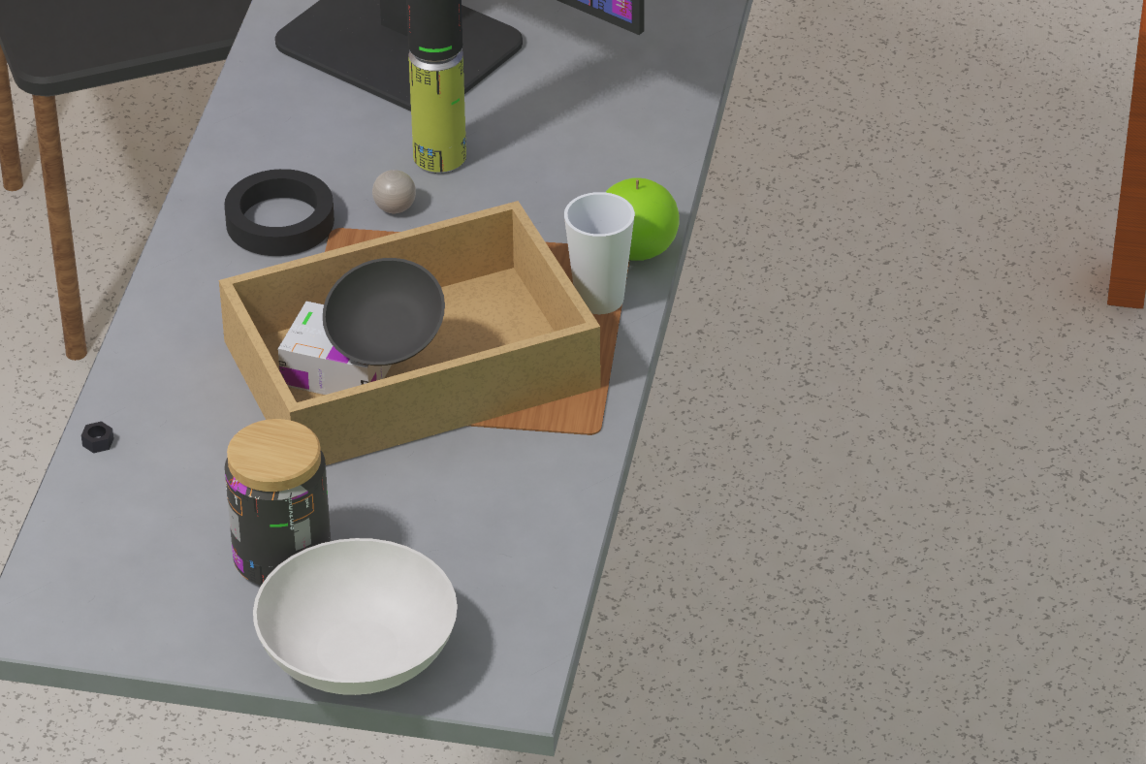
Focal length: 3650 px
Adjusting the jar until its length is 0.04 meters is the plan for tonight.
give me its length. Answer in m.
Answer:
0.12 meters
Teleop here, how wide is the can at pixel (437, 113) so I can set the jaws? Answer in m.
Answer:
0.05 meters
